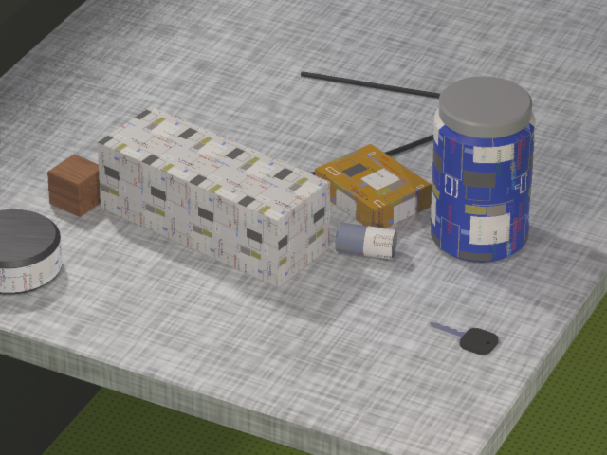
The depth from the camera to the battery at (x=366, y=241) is 8 feet.
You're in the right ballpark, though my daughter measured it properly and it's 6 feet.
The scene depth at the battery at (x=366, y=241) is 6 feet.
